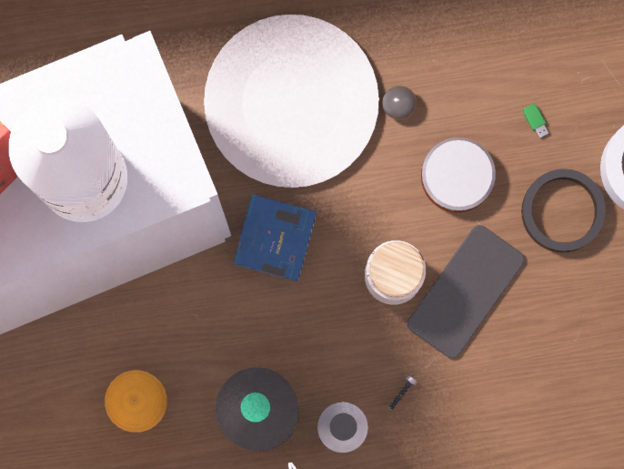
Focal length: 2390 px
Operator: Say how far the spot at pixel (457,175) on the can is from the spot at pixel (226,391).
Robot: 0.4 m
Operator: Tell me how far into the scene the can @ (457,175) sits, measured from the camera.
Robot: 2.8 m
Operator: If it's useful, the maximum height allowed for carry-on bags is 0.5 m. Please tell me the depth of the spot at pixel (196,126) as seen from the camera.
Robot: 2.8 m
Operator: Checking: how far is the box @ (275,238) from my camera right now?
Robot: 2.8 m
